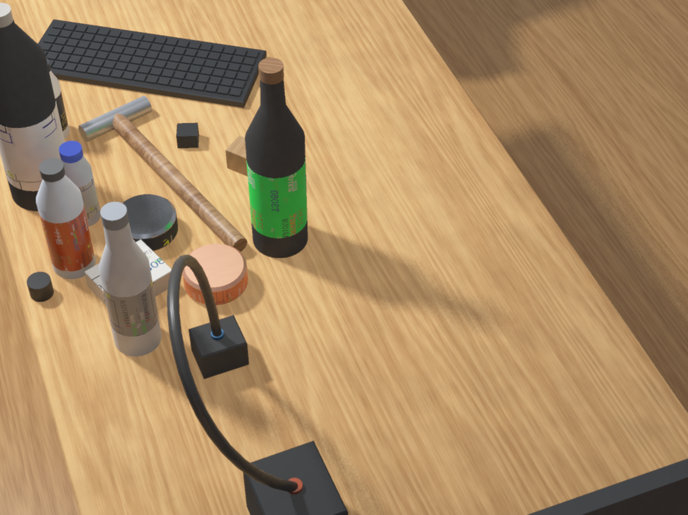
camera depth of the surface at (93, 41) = 1.98 m
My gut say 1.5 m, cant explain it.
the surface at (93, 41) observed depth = 1.98 m
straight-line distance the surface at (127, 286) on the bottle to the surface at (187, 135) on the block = 0.4 m
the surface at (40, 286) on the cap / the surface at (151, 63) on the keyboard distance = 0.48 m
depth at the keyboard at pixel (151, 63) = 1.94 m
